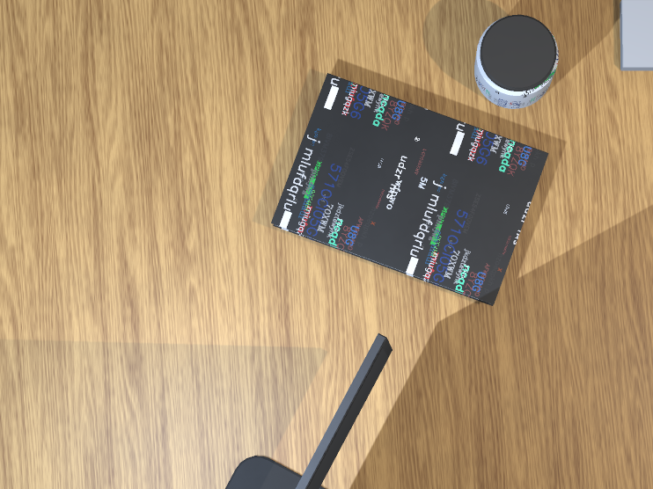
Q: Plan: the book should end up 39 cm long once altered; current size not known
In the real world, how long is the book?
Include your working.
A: Depth ~ 202.8 cm
Edge pixels: (298, 149), (520, 229)
Apparent span = sqrt((520 - 298)**2 + (229 - 149)**2) = 236 px
Focal length ~ 1940 px
Physical span = depth * apparent span / focal length = 202.8 * 236 / 1940 = 24.7 cm
